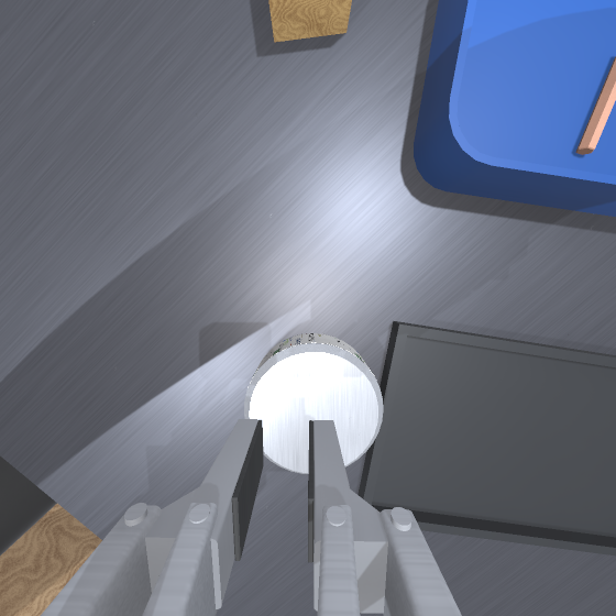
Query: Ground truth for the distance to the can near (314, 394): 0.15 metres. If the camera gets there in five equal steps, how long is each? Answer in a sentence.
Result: That would be 0.03 metres.
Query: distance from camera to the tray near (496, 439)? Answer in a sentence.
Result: The camera sees the tray near (496, 439) at a depth of 0.189 metres.
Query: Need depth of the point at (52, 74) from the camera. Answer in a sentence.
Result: The camera is separated from the point at (52, 74) by 0.158 metres.
